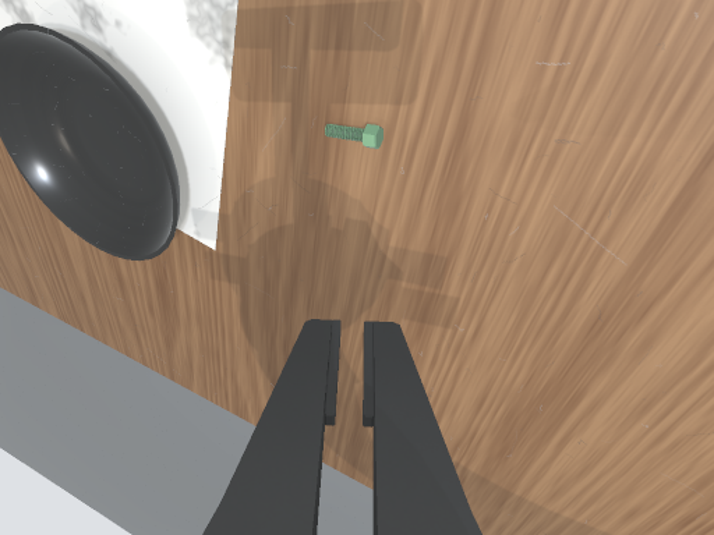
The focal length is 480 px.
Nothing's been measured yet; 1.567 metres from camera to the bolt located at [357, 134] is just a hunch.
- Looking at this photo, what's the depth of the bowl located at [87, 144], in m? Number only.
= 0.298
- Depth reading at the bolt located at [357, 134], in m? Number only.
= 0.209
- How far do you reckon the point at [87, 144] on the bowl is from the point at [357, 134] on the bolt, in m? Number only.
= 0.192
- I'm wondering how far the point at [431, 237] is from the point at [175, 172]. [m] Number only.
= 0.137
